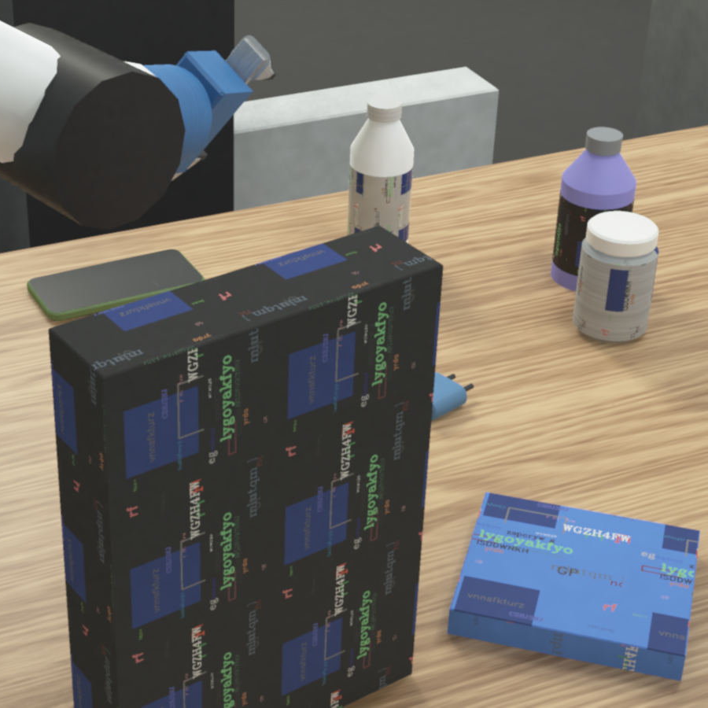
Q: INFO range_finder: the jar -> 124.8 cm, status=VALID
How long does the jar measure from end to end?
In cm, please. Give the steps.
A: Depth ≈ 124.8 cm (as stated)
Edge pixels: (605, 342), (626, 212)
Size in the image = √((626 - 605)² + (342 - 212)²) = 132 px
Focal length ≈ 1630 px
True size = depth × size in the image / focal length = 124.8 × 132 / 1630 = 10.1 cm
